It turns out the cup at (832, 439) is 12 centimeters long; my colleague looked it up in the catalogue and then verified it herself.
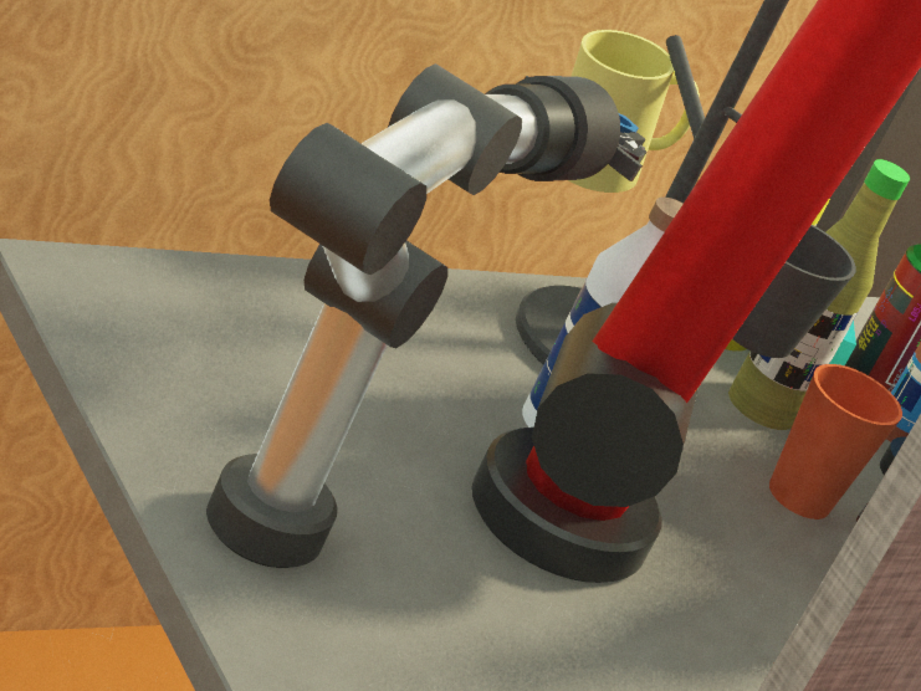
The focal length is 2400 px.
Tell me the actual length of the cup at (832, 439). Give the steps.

Actual size ≈ 12.0 cm (your figure)
There's nothing to calculate: the length is 12.0 cm.
